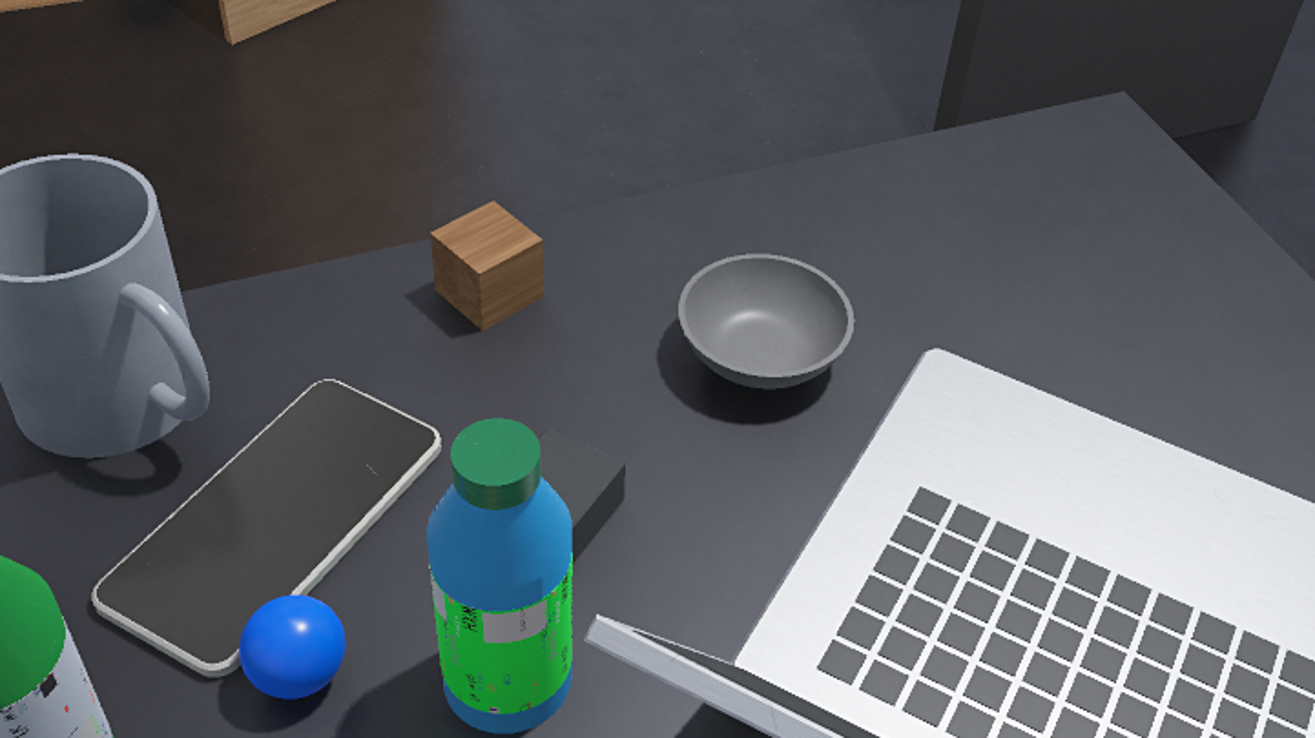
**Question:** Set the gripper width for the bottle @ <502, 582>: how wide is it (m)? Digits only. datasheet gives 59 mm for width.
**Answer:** 0.059

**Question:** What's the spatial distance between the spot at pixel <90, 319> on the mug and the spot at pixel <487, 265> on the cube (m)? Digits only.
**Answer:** 0.217

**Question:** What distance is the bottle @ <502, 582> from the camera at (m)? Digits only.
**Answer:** 0.602

